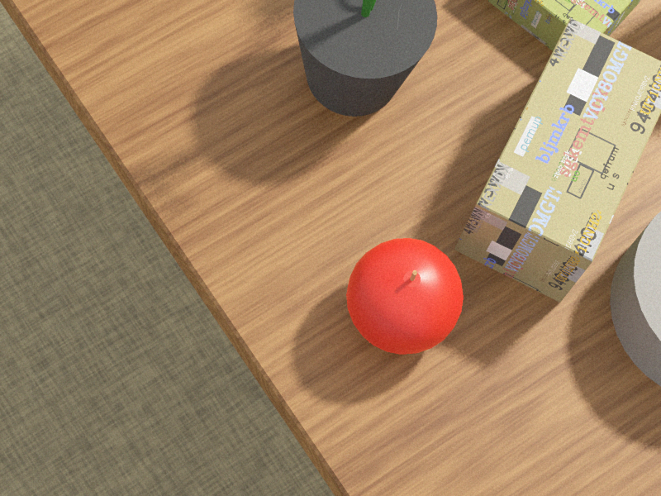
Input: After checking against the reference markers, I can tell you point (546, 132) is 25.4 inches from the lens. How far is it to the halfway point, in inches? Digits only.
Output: 12.7
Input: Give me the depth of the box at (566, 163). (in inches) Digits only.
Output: 25.2
